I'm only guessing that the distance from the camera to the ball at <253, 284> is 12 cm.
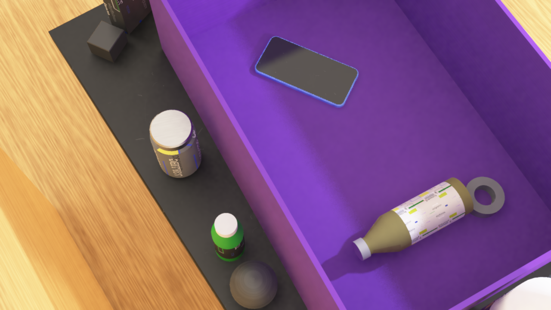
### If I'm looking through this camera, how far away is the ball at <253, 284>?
It's roughly 90 cm from the lens.

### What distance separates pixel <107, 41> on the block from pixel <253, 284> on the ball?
About 46.9 cm.

